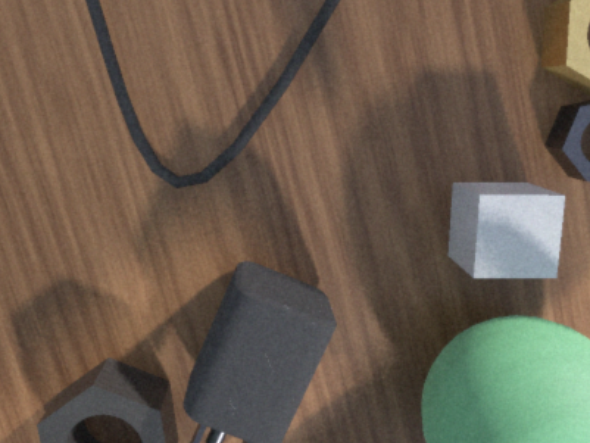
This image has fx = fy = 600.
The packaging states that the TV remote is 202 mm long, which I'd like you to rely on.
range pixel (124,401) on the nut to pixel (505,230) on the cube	104 mm
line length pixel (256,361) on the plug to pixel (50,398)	69 mm
